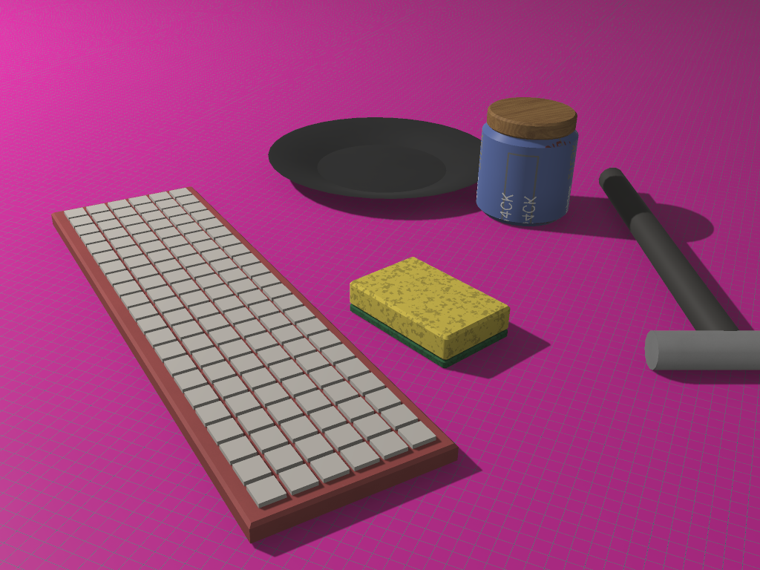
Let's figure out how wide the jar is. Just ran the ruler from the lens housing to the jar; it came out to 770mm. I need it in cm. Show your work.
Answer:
Depth: about 77.0 cm, as given
Endpoints: (480, 155), (574, 168)
Size in the image = sqrt((574 - 480)^2 + (168 - 155)^2) = 95 px
Focal length: about 860 px
Actual size = depth * size in the image / focal length = 77.0 * 95 / 860 = 8.5 cm
